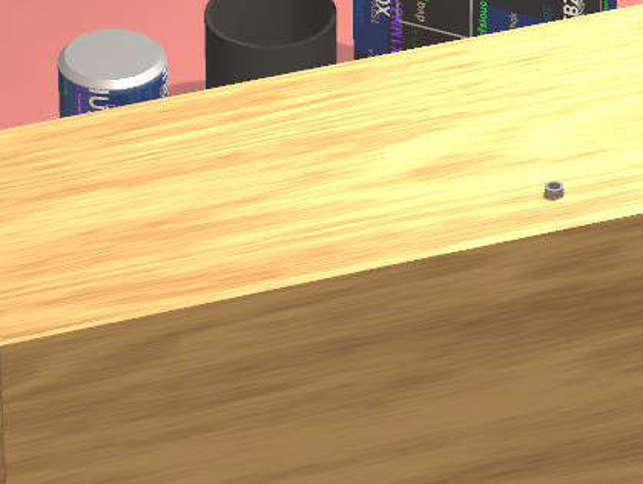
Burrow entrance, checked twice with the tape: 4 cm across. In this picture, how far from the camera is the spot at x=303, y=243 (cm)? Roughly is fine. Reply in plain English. Close to 325 cm.
